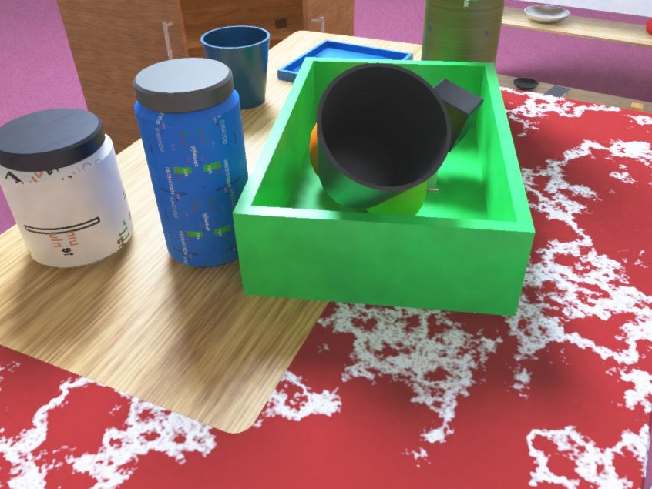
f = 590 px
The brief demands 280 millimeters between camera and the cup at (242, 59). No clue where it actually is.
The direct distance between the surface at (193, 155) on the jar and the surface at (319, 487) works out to 228 millimeters.
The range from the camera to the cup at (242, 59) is 660 millimeters.
